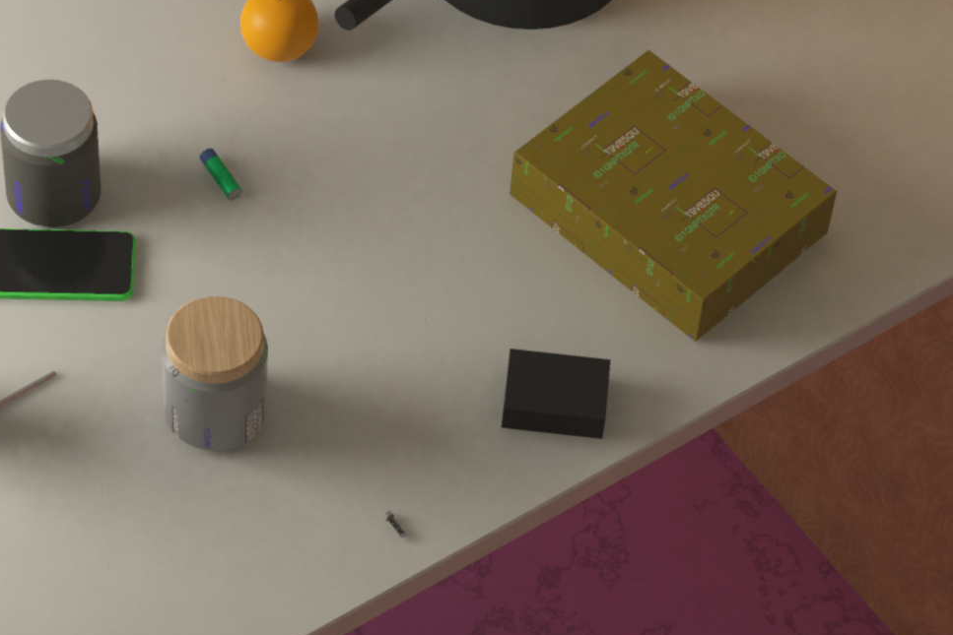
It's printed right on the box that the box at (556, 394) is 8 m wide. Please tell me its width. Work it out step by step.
8 m can't be right, so I'll go by the picture.
Distance from the camera ≈ 262.8 cm
Endpoints: (506, 388), (606, 399)
Size in the image = sqrt((606 - 506)^2 + (399 - 388)^2) = 101 px
Focal length ≈ 3290 px
Physical size = distance from the camera * size in the image / focal length = 262.8 * 101 / 3290 = 8.1 cm
